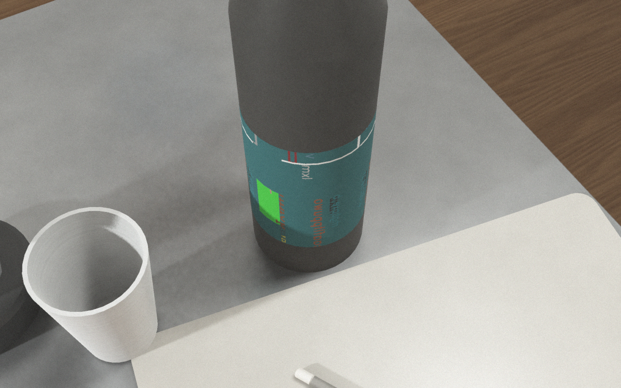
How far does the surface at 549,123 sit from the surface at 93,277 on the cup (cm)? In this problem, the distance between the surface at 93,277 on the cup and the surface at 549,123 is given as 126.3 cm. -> 126.3
